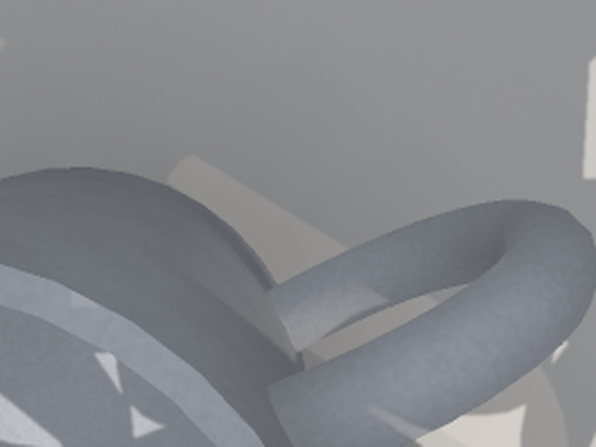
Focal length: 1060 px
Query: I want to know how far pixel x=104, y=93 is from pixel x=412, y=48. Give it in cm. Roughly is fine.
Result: 5
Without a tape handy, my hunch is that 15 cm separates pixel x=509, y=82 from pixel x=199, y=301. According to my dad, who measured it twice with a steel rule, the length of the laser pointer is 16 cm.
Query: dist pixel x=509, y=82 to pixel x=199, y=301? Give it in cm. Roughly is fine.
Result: 8
